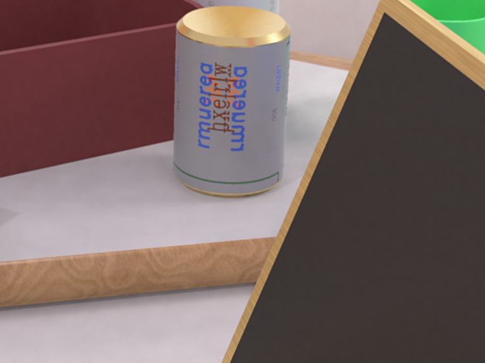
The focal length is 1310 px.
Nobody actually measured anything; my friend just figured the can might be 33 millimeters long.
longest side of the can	125 millimeters
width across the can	72 millimeters
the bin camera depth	855 millimeters
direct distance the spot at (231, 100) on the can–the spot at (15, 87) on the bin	144 millimeters
